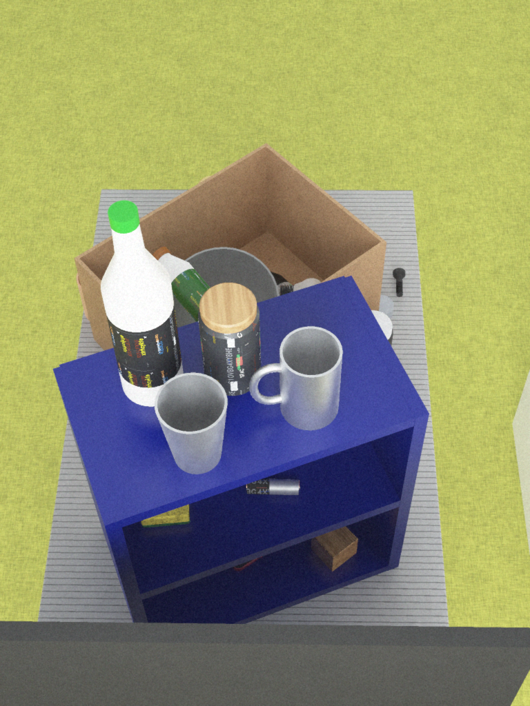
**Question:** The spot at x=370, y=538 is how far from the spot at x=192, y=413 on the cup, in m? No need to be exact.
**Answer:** 0.5

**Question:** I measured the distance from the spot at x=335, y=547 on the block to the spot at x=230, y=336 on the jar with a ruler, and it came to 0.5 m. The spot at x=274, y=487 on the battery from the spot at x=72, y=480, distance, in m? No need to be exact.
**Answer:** 0.4

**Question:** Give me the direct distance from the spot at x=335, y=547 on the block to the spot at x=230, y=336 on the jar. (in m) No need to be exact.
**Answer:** 0.5

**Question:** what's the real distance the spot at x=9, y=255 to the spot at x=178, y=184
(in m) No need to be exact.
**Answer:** 0.5

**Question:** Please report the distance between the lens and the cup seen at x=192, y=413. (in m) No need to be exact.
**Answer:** 1.2

